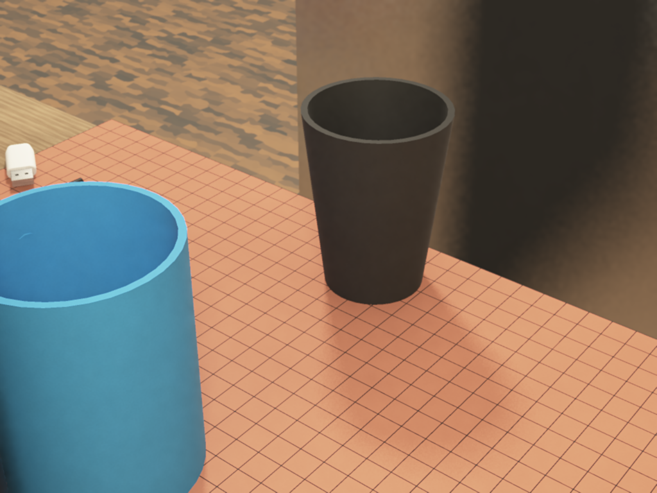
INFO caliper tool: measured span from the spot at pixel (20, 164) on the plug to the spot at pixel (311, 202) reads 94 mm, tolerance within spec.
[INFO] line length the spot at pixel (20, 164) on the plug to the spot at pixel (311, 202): 94 mm
